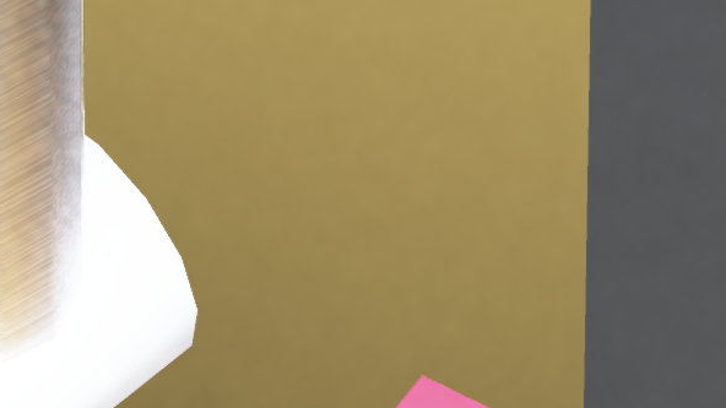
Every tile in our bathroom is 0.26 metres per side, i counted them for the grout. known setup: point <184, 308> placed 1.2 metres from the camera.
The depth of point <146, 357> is 1.2 metres.
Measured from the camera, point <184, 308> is 1.2 metres away.
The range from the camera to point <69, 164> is 1.11 metres.
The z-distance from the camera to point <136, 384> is 1.21 metres.
